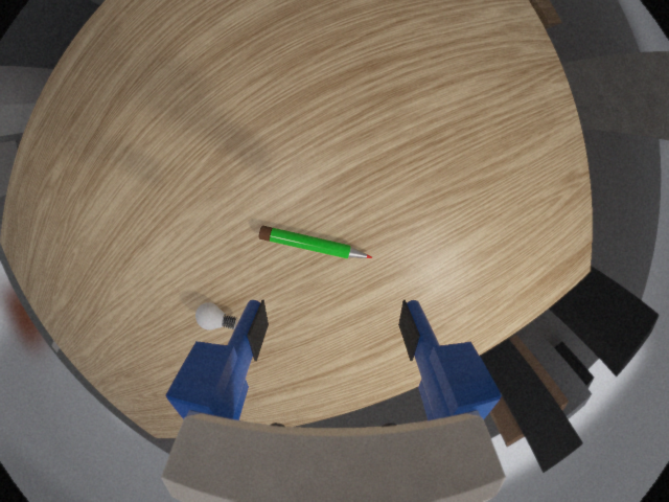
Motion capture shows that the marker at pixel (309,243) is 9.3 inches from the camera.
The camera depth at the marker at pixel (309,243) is 9.3 inches.
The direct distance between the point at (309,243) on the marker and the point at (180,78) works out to 9 inches.
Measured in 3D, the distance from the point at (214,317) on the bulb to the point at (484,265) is 13.1 inches.
